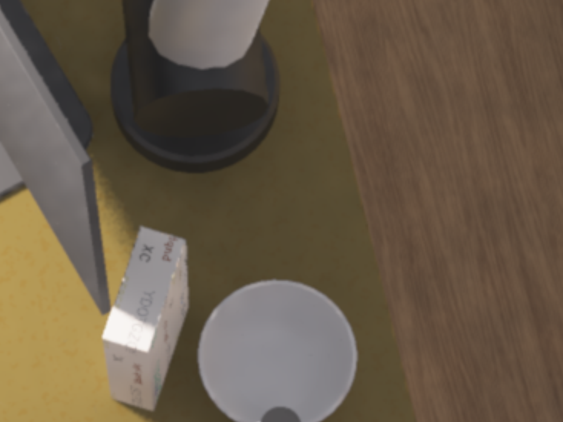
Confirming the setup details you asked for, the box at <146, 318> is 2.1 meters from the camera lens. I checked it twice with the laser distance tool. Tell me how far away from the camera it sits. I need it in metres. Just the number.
2.1
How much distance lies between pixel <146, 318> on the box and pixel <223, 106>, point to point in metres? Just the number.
0.2
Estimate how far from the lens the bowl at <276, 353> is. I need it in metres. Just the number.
2.3
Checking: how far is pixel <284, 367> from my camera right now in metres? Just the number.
2.3
